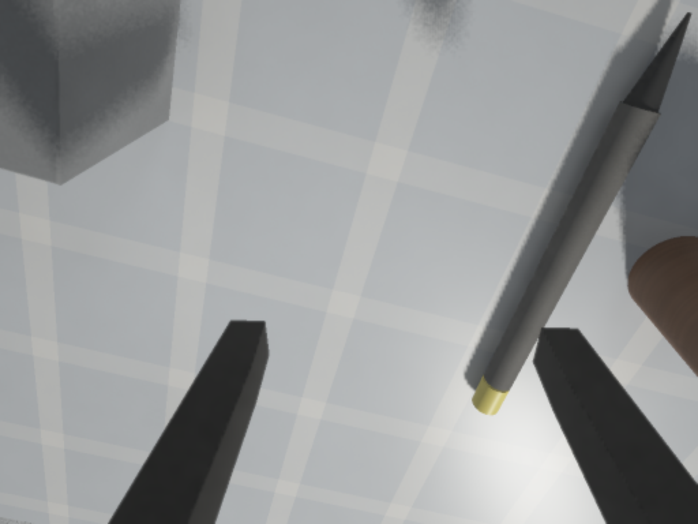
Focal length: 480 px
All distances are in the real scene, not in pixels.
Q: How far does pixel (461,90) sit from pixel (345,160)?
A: That's roughly 4cm.
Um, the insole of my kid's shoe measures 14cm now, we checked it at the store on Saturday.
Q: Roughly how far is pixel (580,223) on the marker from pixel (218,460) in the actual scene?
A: ~12.2cm
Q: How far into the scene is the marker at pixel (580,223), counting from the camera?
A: 14.6cm from the camera.
